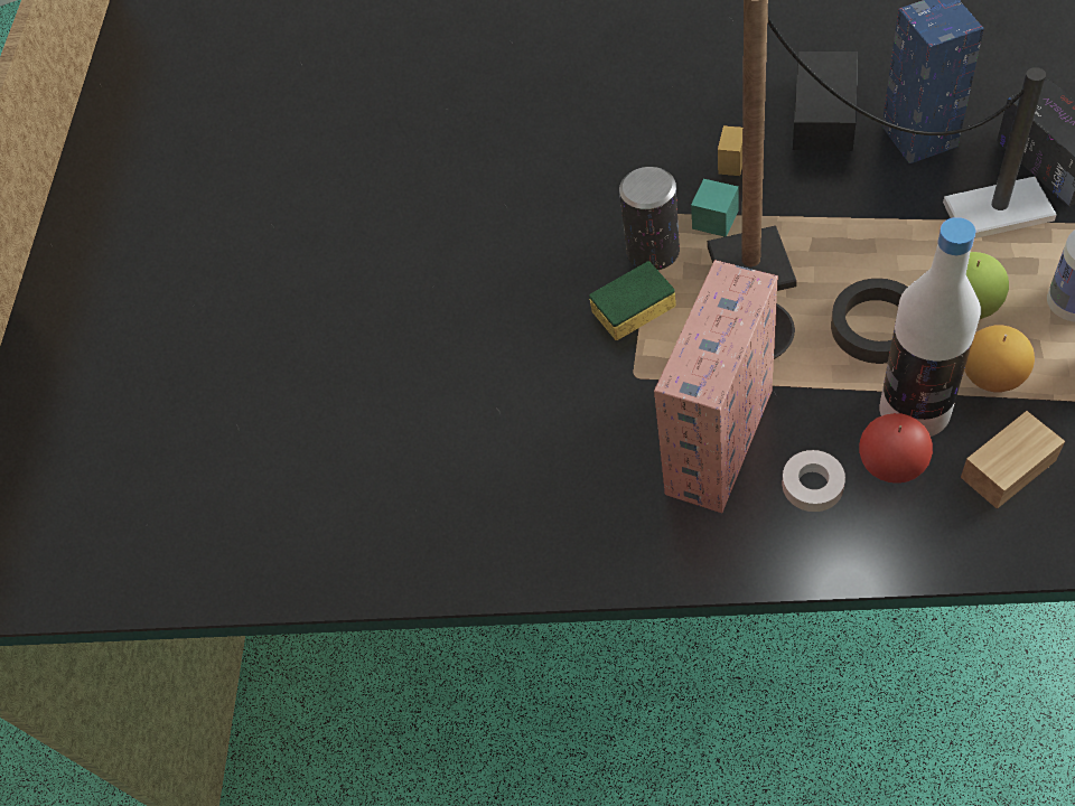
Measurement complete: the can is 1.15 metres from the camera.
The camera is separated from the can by 1.15 metres.
